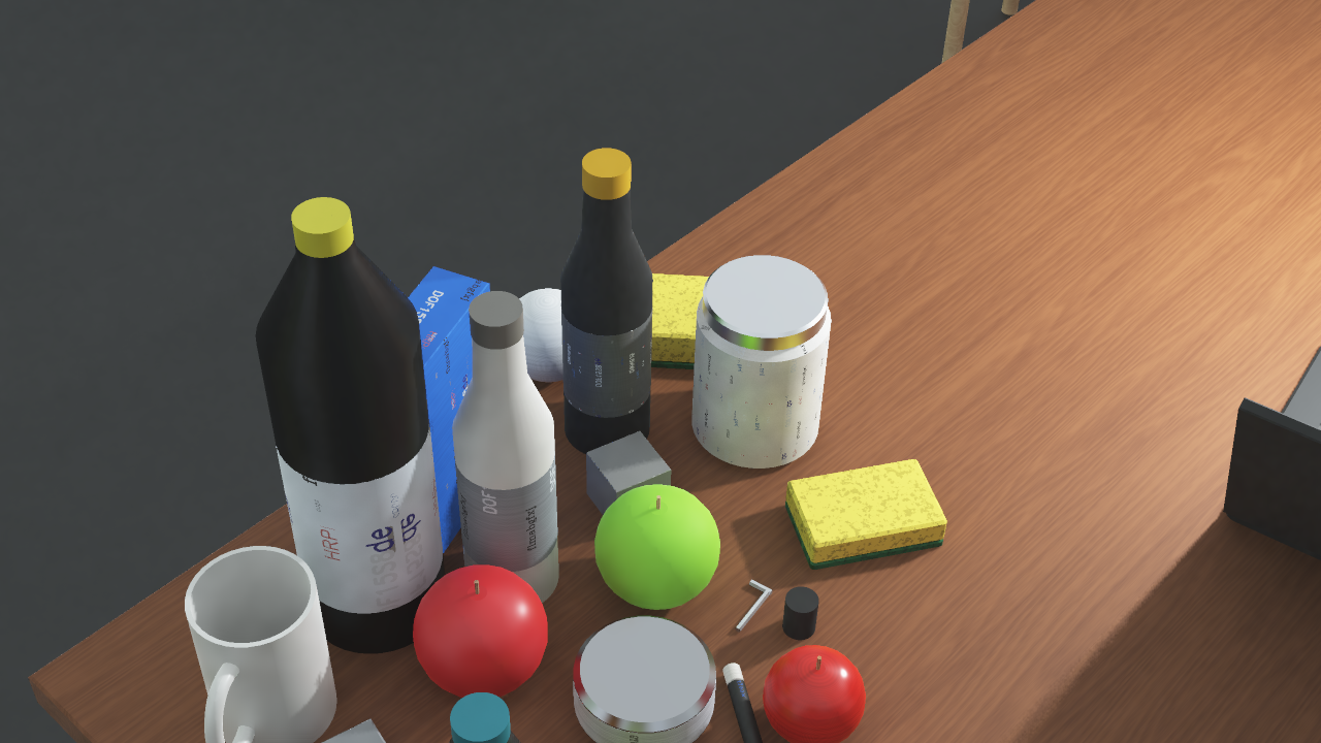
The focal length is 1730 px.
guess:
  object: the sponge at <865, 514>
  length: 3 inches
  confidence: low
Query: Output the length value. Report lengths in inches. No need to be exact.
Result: 4 inches
